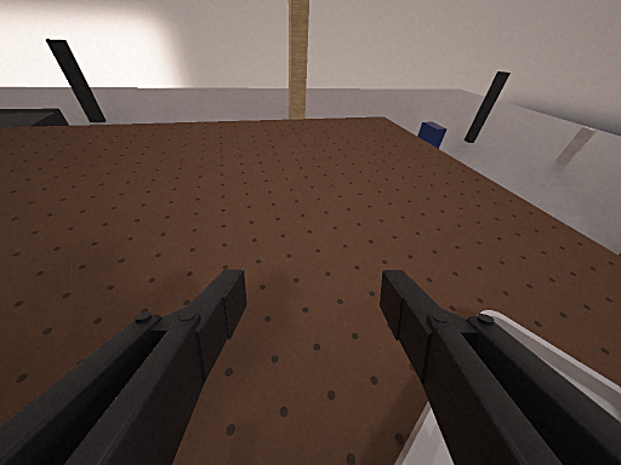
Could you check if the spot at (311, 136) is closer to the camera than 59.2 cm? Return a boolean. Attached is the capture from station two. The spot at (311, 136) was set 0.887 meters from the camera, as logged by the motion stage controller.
False

